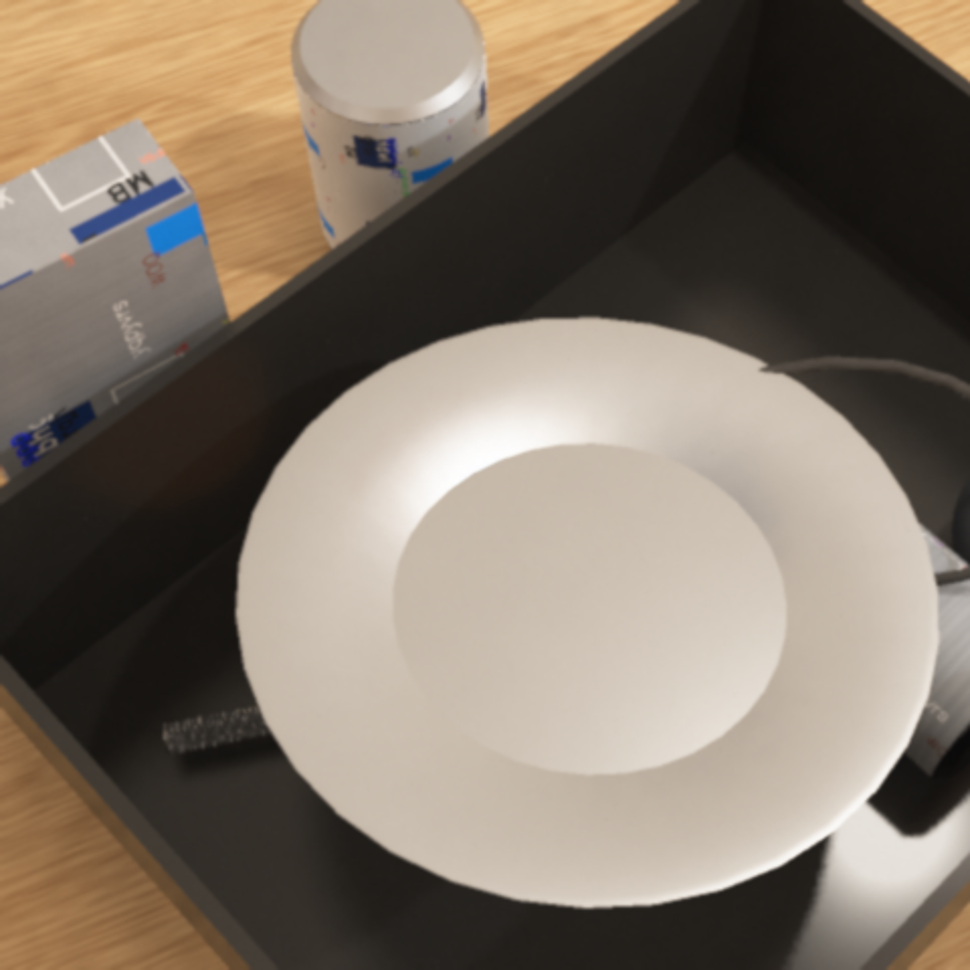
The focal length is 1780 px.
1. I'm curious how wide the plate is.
Somewhere near 22.5 centimetres.
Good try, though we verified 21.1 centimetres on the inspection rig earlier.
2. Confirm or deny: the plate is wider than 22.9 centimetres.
No.
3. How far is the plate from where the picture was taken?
Depth: 55 centimetres.
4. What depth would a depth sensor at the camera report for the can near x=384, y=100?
It's 62.3 centimetres away.
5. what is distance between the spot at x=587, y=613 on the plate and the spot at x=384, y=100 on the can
I get 20.3 centimetres.
